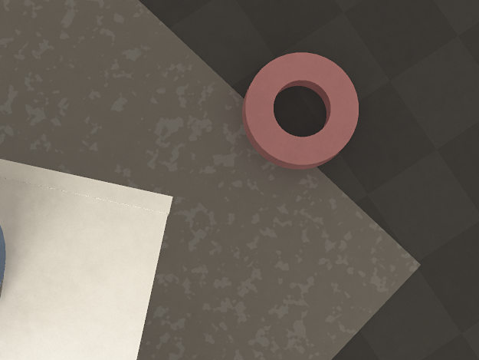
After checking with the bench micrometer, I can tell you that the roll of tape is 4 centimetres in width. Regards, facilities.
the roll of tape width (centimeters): 4
